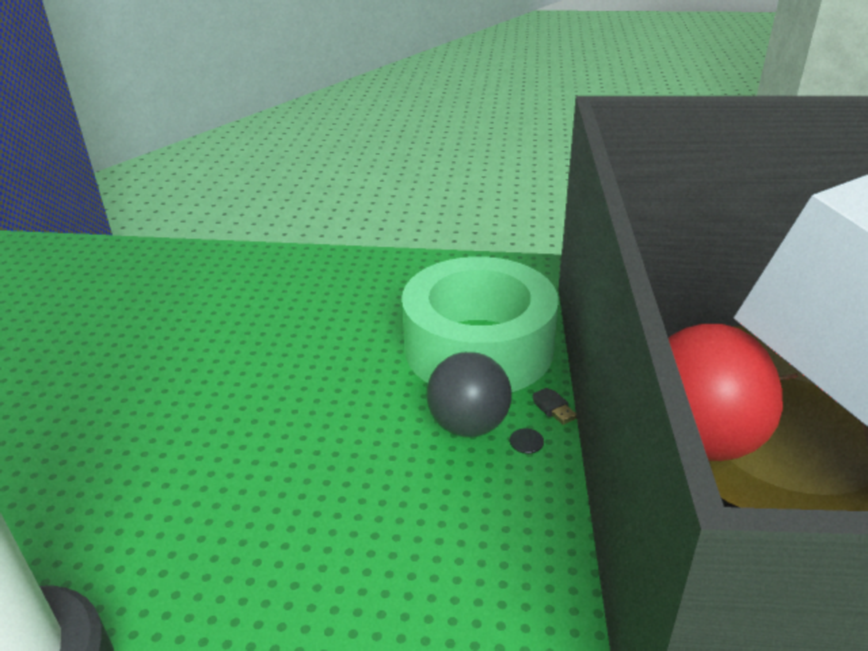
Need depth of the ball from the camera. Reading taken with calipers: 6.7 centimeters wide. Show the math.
Real span = 6.7 cm (as stated)
Endpoints: (426, 394), (510, 394)
Apparent span = 510 - 426 = 84 px
Focal length ≈ 760 px
Depth = focal length · real span / apparent span = 760 · 6.7 / 84 = 60.6 cm
